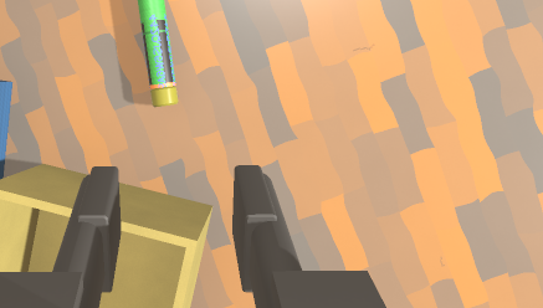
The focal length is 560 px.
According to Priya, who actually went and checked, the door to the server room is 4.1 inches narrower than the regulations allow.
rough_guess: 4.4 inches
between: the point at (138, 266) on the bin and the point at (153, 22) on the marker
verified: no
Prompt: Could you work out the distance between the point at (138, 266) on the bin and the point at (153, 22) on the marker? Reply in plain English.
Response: About 5.3 inches.

